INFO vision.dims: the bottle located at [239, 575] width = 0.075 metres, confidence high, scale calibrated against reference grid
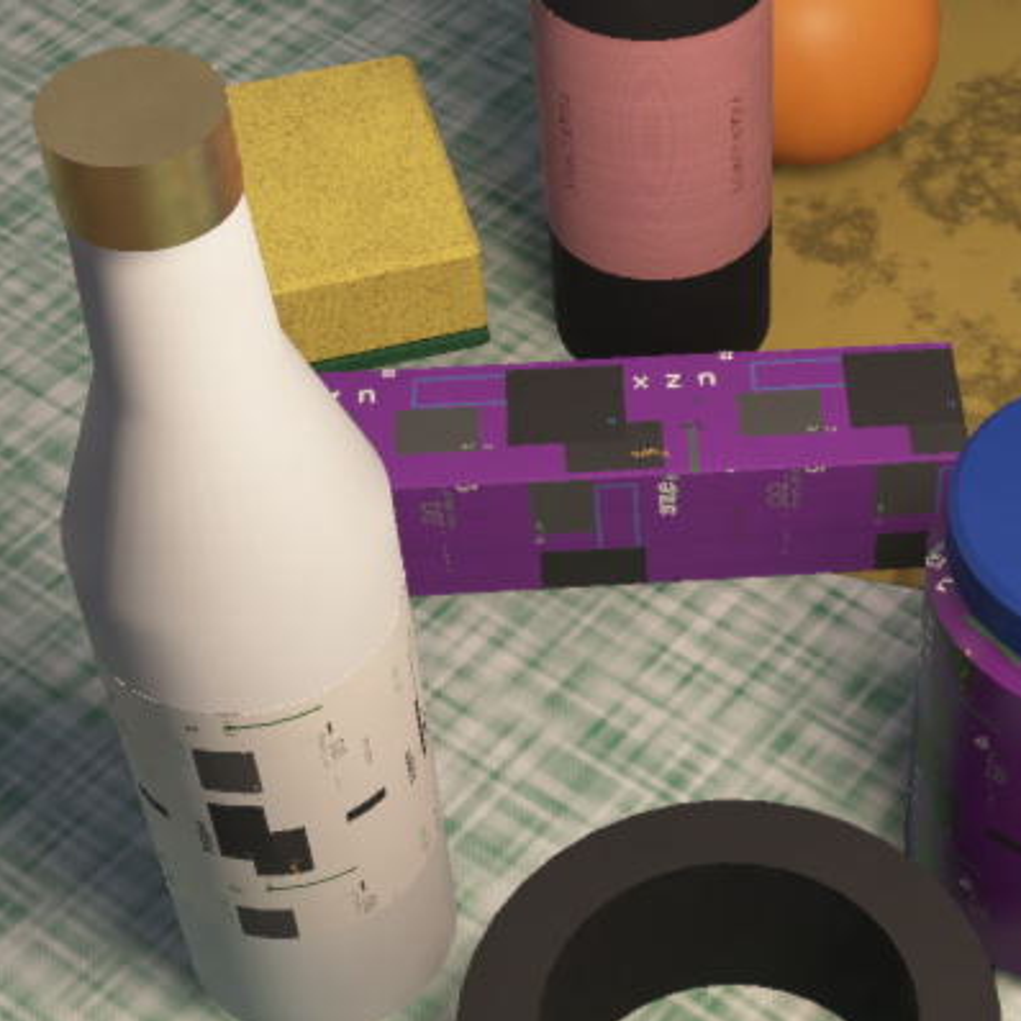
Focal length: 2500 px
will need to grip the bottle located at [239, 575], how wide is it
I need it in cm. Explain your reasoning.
True span ≈ 7.5 cm (your figure)
Answer: 7.5 cm
